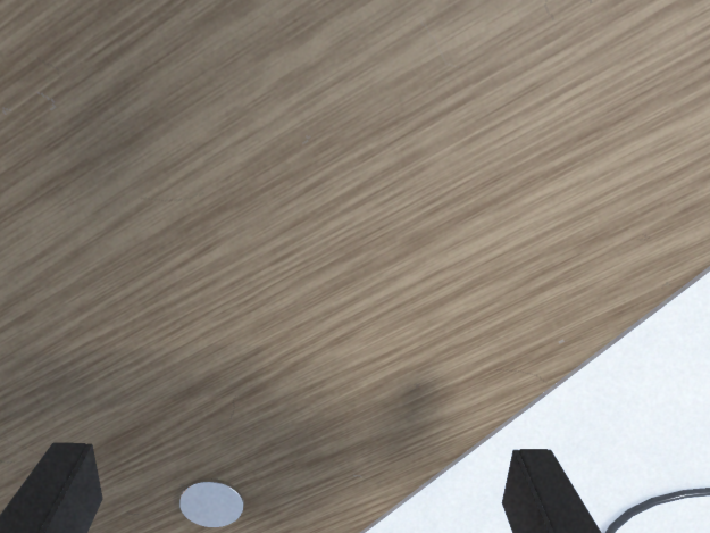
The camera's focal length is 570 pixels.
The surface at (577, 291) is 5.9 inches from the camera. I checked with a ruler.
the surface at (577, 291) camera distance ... 5.9 inches
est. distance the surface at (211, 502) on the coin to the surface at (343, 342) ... 2.8 inches
